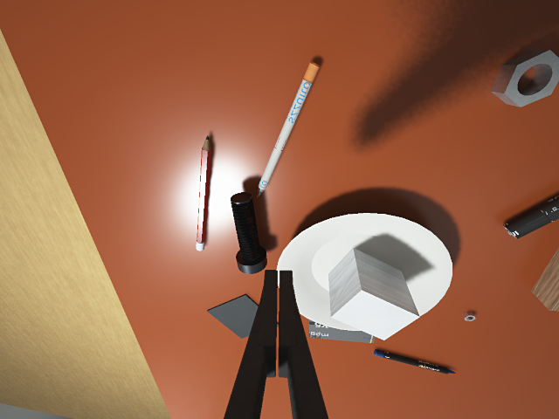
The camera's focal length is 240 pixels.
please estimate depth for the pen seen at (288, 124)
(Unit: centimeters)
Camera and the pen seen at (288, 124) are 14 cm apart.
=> 14
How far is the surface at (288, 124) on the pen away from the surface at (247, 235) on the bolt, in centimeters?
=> 8.1
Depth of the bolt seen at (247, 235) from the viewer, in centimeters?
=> 17.2
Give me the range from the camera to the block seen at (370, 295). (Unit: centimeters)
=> 15.3
